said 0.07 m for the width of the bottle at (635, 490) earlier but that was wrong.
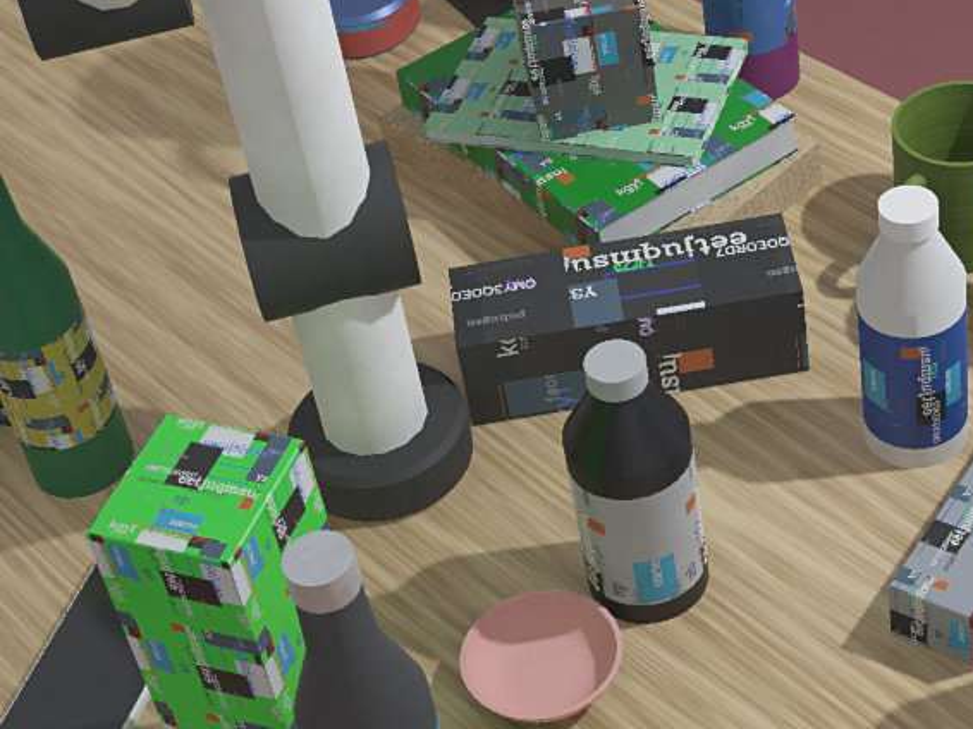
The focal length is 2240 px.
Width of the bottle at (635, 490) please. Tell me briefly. About 0.06 m.
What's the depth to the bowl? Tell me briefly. Roughly 1.15 m.
